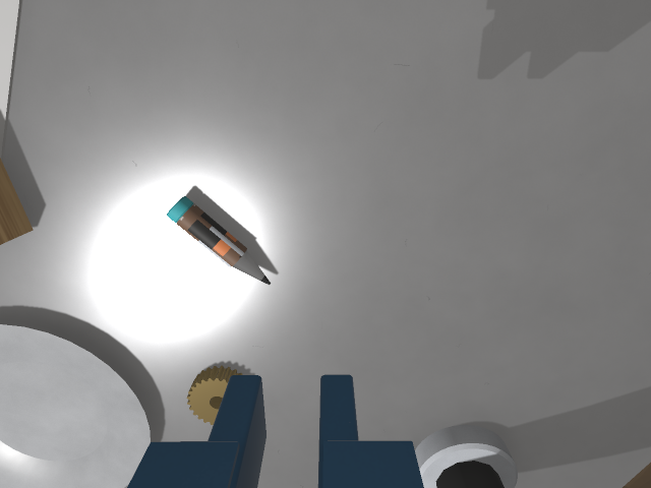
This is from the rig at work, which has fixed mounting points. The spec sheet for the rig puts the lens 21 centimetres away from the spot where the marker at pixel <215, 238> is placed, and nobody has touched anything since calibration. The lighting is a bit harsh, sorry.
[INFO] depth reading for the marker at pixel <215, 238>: 21 centimetres
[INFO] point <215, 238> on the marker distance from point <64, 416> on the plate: 18.8 centimetres
